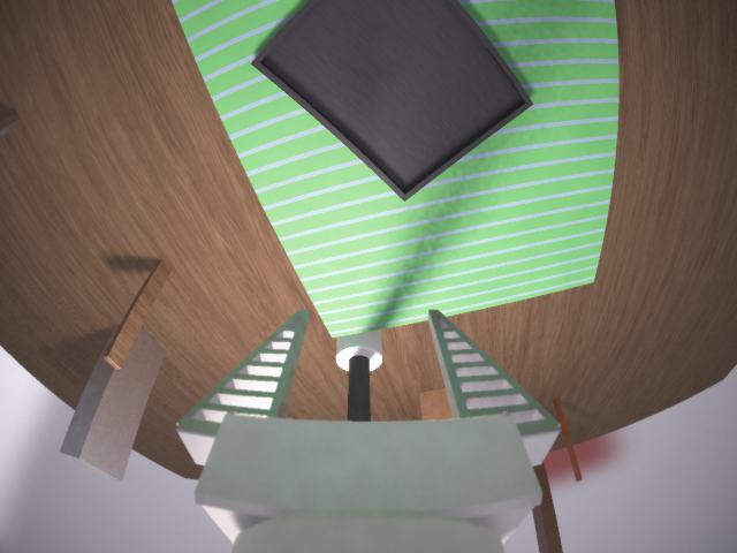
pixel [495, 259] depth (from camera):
50.8cm
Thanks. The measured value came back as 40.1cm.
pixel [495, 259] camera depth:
40.1cm
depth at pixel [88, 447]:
88.7cm
